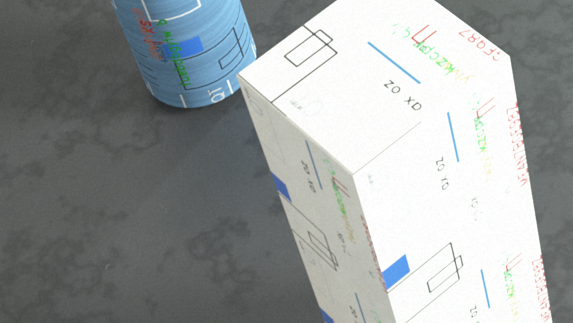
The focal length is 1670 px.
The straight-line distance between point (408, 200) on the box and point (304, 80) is 2.2 in.
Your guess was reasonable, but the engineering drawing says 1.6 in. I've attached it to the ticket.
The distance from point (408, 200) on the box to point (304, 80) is 1.6 in.
